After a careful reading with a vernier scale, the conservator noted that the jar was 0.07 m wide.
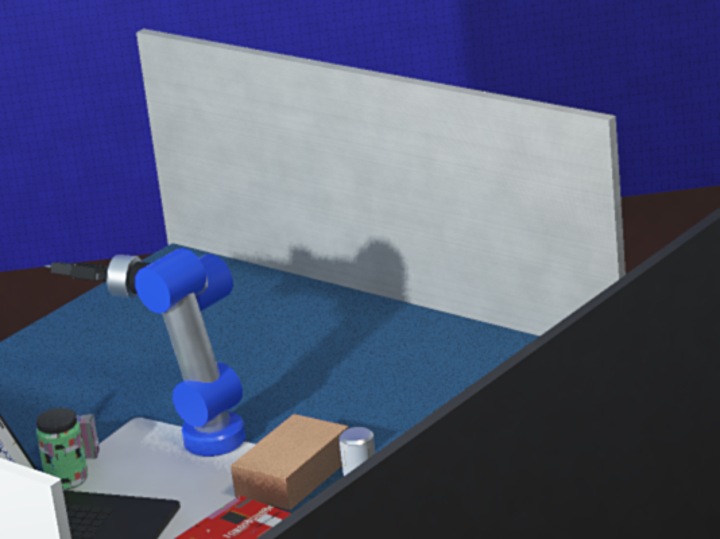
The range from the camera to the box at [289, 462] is 4.17 m.
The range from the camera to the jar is 4.26 m.
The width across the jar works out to 0.07 m.
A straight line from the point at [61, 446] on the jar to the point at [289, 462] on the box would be 0.39 m long.
